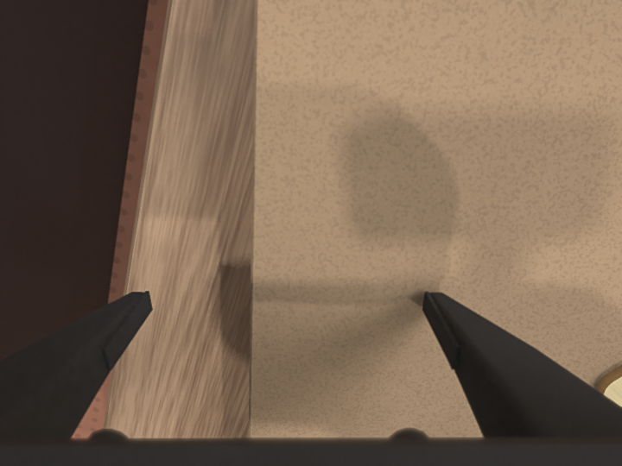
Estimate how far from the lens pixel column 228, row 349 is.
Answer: 6.1 in
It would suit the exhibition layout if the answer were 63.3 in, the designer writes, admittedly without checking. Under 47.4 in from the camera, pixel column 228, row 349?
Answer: yes
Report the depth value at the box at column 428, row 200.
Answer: 3.6 in
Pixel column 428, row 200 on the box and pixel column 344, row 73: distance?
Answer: 1.4 in
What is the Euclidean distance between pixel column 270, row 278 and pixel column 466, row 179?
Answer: 2.2 in
